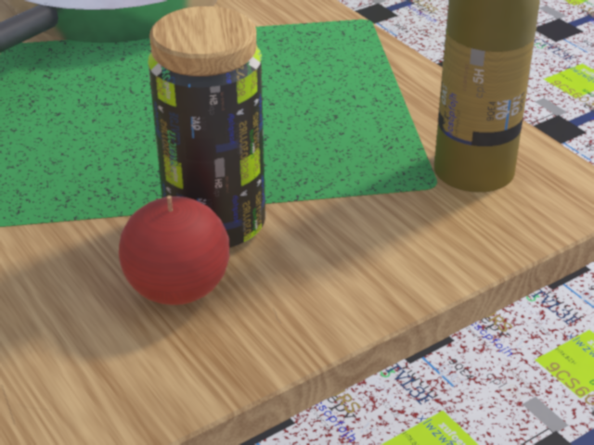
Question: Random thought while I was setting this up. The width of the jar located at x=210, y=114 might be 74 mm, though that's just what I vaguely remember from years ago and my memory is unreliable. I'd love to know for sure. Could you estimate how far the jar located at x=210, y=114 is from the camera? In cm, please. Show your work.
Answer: Physical size ~ 6.8 cm
Edge pixels: (155, 128), (263, 125)
Apparent size = sqrt((263 - 155)**2 + (128 - 125)**2) = 108 px
Focal length ~ 1090 px
Distance from the camera = focal length * physical size / apparent size = 1090 * 6.8 / 108 = 68.6 cm
